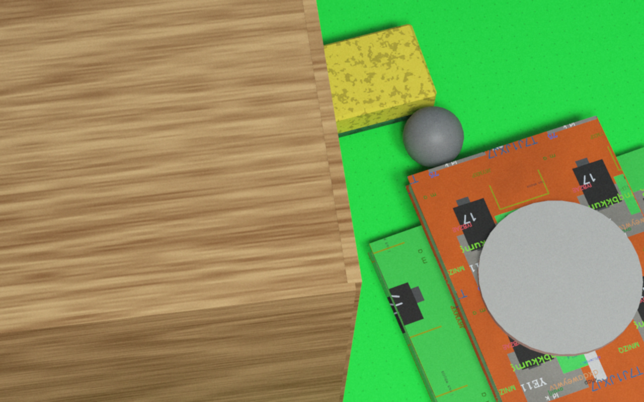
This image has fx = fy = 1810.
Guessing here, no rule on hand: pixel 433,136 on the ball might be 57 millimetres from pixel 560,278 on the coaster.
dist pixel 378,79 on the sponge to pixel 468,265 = 142 millimetres
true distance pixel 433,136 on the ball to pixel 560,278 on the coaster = 122 millimetres
